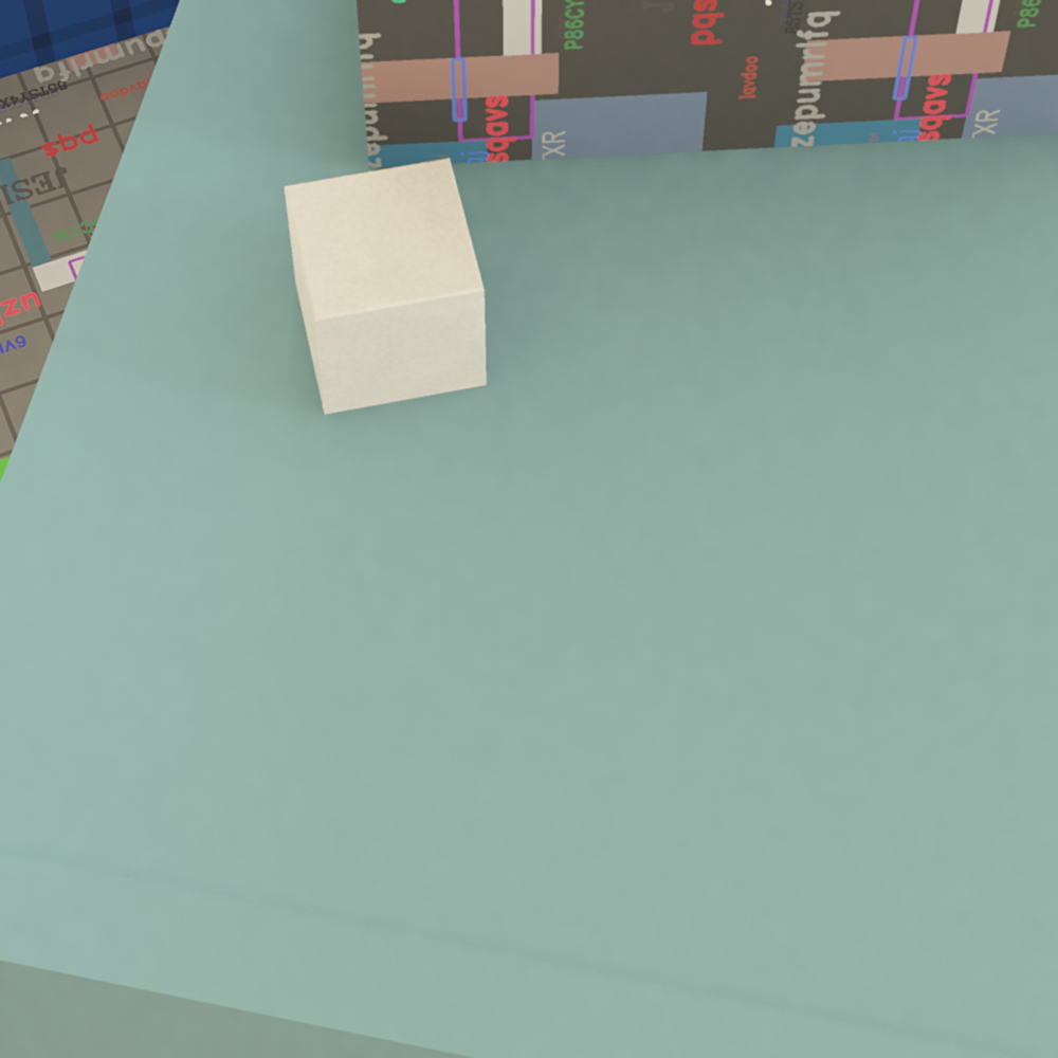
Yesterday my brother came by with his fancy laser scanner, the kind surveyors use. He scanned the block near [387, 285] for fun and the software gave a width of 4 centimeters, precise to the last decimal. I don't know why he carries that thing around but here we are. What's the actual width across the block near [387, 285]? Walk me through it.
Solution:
True size ≈ 4.0 cm (as stated)
There's nothing to calculate: the width is 4.0 cm.
